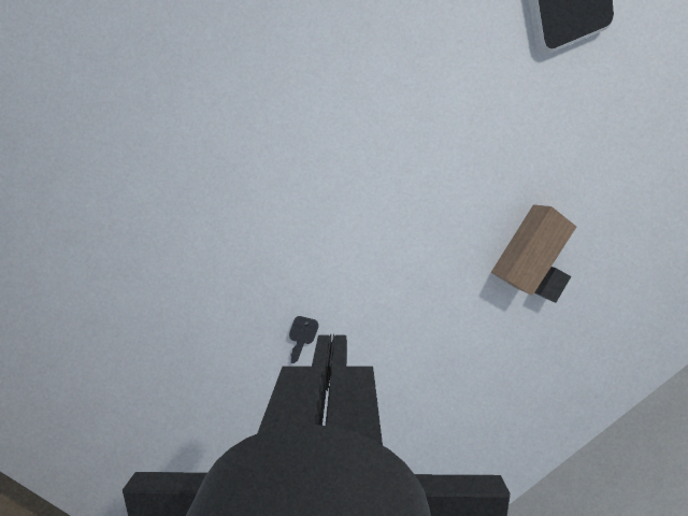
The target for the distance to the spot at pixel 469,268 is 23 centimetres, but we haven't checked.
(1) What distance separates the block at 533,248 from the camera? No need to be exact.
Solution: 28 centimetres
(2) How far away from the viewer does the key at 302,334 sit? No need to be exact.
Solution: 26 centimetres
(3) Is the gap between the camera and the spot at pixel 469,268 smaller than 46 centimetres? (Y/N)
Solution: Y
